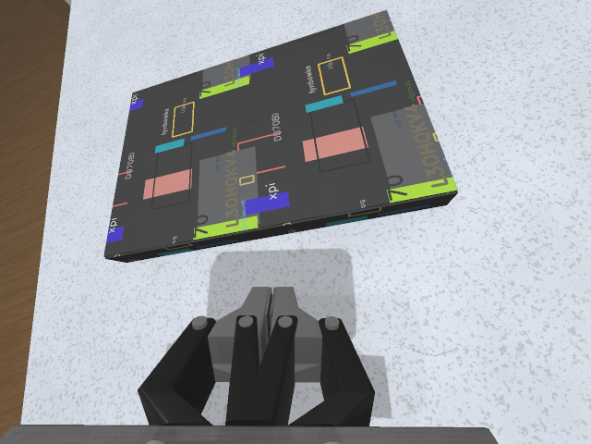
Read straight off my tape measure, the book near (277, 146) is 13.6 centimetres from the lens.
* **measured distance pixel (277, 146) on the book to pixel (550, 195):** 13.5 centimetres.
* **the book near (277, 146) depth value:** 13.6 centimetres.
